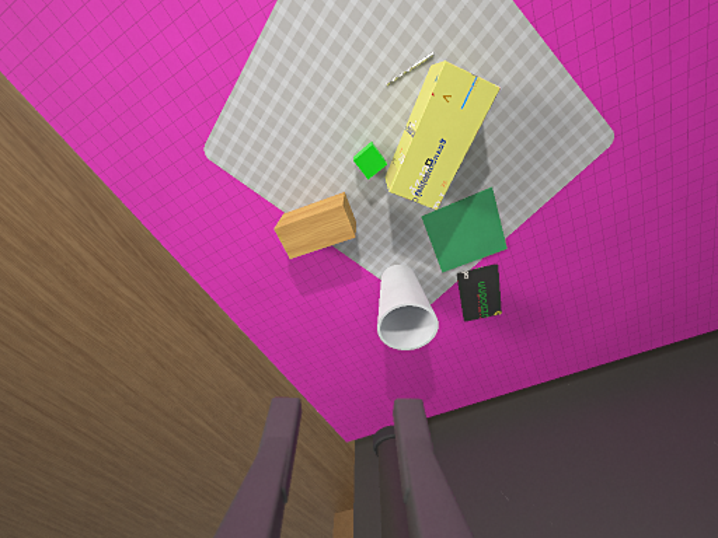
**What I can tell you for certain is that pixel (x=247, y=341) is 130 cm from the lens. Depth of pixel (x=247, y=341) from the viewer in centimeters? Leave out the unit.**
130

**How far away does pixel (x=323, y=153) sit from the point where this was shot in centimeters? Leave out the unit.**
30.8

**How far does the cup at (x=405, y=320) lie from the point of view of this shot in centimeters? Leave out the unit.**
34.6

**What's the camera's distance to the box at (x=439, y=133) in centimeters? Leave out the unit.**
24.9

